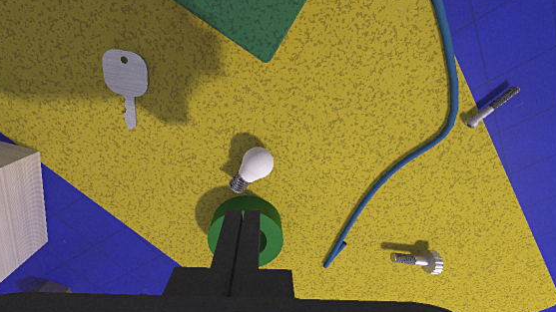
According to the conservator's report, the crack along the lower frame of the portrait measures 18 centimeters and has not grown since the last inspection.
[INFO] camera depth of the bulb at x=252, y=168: 14.6 centimeters
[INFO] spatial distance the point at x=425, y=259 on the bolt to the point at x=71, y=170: 28.5 centimeters
